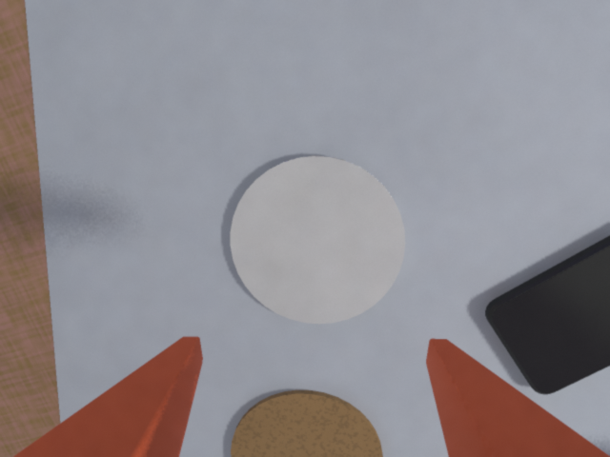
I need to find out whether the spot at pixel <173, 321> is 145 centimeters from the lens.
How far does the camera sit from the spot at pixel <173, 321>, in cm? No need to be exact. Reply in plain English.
27 centimeters from the camera.
